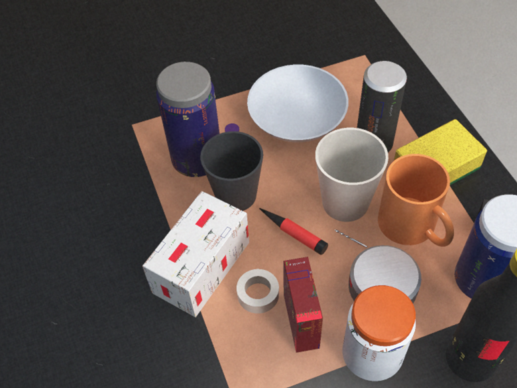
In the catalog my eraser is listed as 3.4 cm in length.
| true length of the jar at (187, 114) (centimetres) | 15.8 |
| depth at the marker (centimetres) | 87.9 |
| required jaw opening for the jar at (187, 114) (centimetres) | 6.8 |
